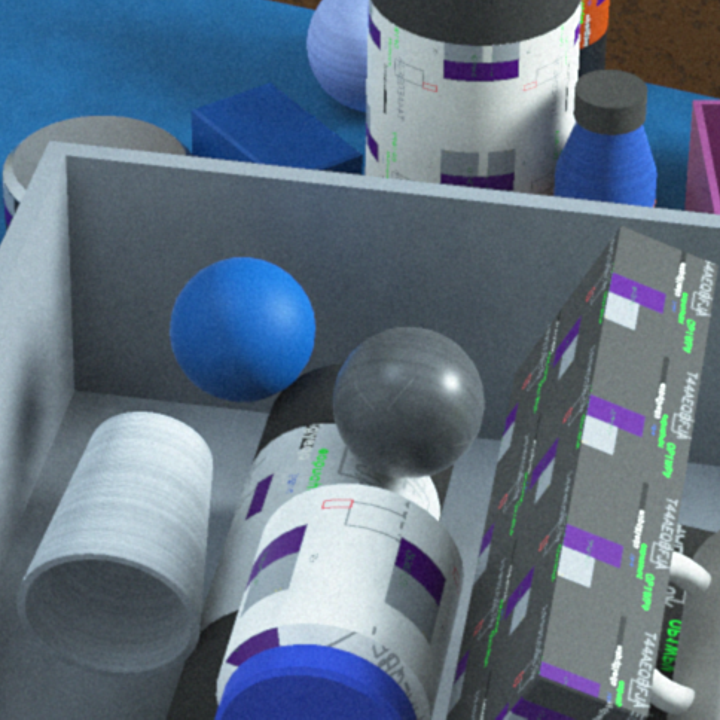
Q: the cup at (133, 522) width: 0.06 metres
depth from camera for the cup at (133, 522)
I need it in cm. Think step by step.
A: Real span = 6.0 cm, as given
Endpoints: (57, 511), (202, 580)
Apparent span = sqrt((202 - 57)^2 + (580 - 511)^2) = 161 px
Focal length ≈ 3750 px
Depth = focal length * real span / apparent span = 3750 * 6.0 / 161 = 139.8 cm
